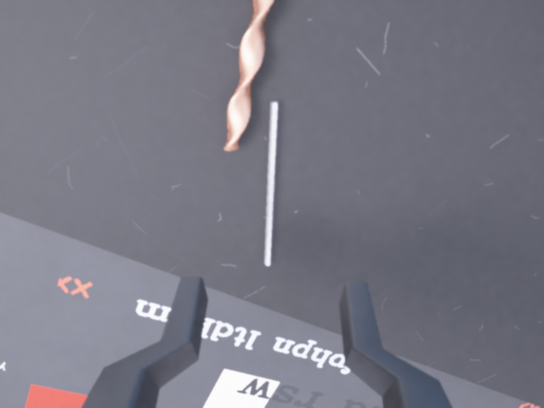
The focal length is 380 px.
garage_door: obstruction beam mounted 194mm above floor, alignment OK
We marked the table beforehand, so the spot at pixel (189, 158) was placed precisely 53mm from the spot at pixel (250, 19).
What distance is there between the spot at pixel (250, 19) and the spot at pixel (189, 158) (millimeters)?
53mm.
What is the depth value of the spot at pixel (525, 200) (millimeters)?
165mm.
